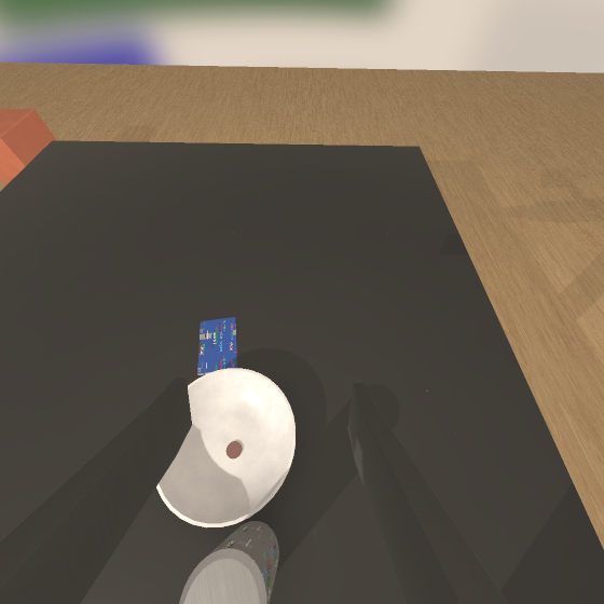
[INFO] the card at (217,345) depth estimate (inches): 15
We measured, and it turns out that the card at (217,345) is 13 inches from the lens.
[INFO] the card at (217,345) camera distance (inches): 13
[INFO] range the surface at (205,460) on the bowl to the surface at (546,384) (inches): 54
